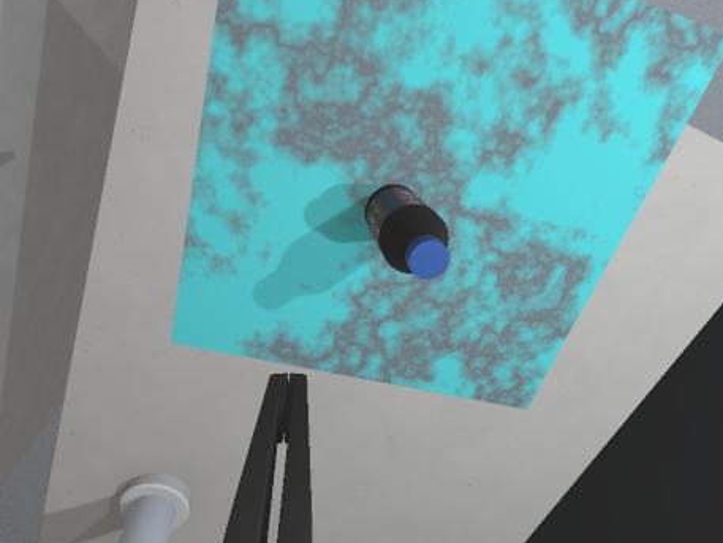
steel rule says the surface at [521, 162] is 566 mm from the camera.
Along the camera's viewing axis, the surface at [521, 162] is 566 mm out.
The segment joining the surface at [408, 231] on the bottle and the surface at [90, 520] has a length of 709 mm.
